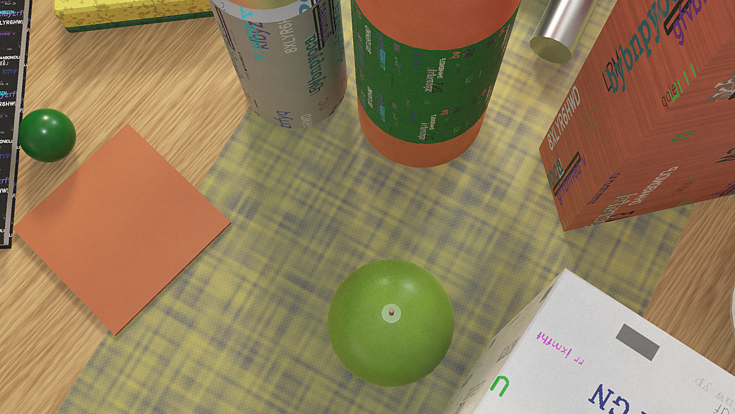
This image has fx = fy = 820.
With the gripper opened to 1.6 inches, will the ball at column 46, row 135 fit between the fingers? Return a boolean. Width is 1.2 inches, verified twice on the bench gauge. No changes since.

true

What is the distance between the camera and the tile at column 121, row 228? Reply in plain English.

18.4 inches.

